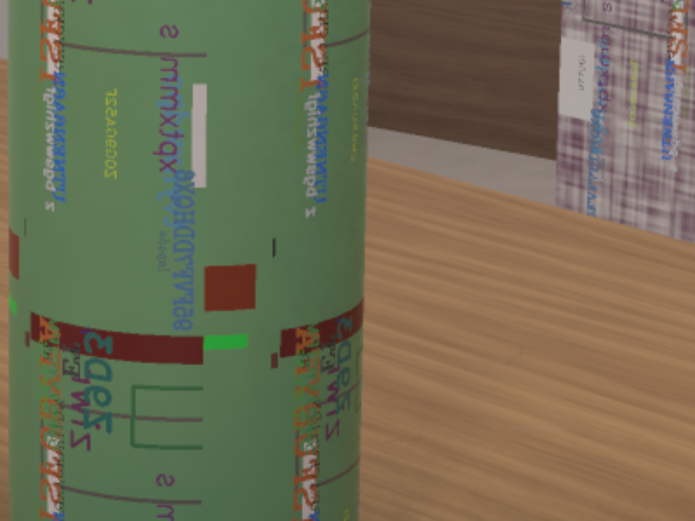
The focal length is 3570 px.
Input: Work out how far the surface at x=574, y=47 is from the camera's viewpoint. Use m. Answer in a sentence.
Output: The distance from the camera to the surface at x=574, y=47 is 2.369 m.
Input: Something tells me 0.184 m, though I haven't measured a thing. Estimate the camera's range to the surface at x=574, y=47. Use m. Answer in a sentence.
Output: The surface at x=574, y=47 sits 2.369 m from the camera.
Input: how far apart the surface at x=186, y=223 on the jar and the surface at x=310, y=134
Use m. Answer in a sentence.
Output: The distance from the surface at x=186, y=223 on the jar to the surface at x=310, y=134 is 0.029 m.
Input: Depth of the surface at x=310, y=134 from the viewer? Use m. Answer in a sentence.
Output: The camera is separated from the surface at x=310, y=134 by 0.681 m.
